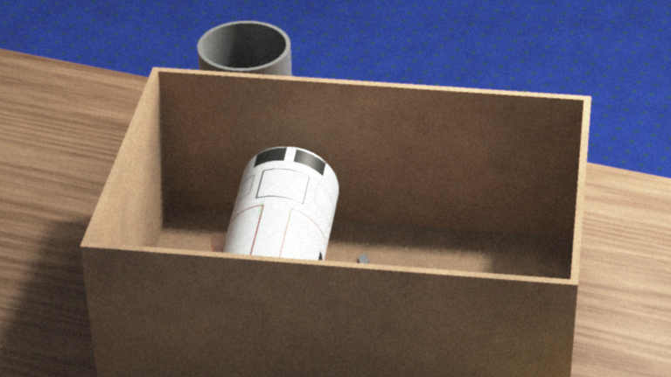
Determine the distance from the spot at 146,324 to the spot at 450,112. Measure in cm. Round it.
Somewhere around 26 cm.

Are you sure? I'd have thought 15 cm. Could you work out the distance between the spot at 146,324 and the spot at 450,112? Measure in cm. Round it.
My estimate is 26 cm.

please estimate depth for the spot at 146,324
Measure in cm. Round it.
116 cm from the camera.

